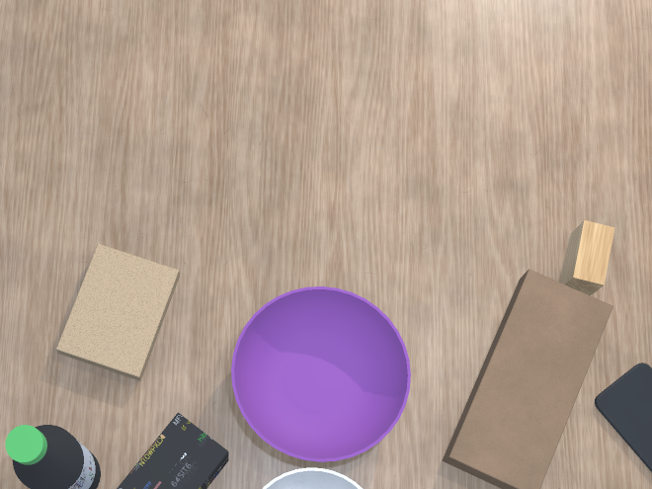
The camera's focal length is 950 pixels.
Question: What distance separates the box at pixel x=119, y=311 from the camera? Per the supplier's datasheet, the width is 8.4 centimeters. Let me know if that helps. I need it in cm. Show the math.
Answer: Actual size = 8.4 cm (from the question)
Endpoints: (77, 296), (160, 326)
Size in pixels = √((160 - 77)² + (326 - 296)²) = 88 px
Depth = focal length × actual size / size in pixels = 950 × 8.4 / 88 = 90.7 cm
